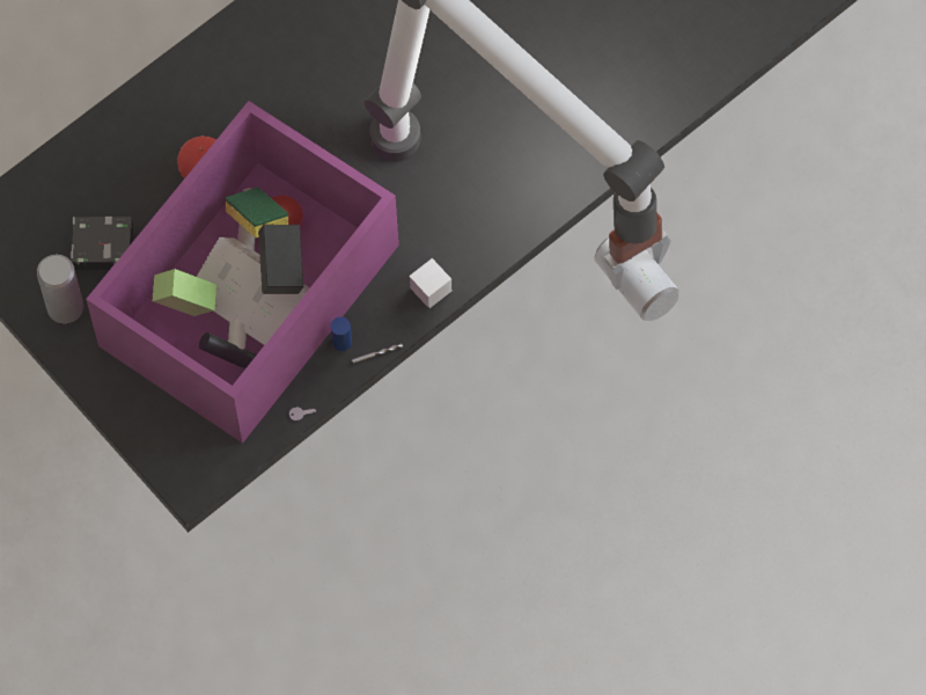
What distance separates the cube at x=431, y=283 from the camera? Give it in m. About 5.4 m.
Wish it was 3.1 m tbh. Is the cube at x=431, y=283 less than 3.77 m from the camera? Nope.
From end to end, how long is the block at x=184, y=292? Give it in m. About 0.09 m.
